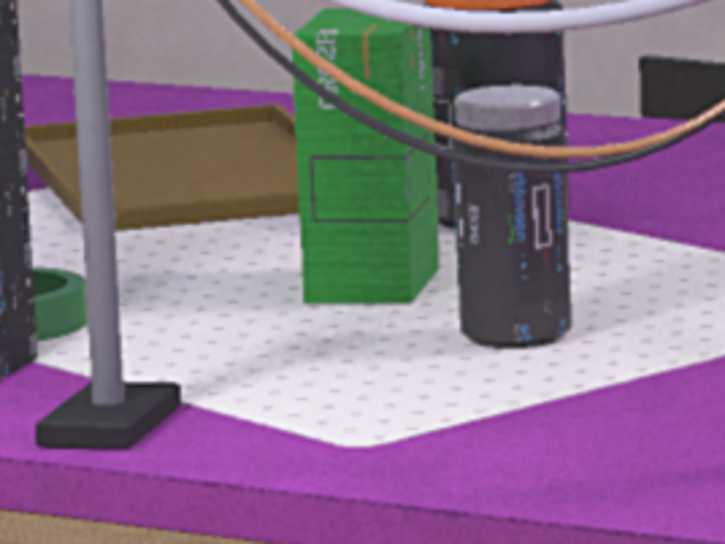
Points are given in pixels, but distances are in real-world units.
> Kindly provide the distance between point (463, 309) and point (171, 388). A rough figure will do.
0.2 m
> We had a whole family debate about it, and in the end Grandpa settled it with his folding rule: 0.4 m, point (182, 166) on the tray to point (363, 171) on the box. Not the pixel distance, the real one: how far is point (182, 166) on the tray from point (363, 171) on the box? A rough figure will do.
0.4 m
